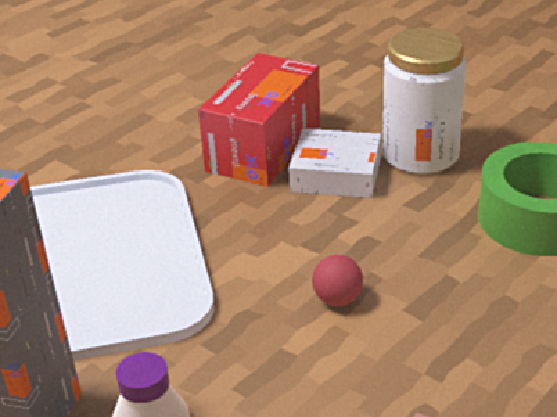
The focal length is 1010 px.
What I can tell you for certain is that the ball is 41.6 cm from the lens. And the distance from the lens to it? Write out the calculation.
Distance from the camera = 41.6 cm (as stated)
No estimate is needed, so the answer is 41.6 cm.
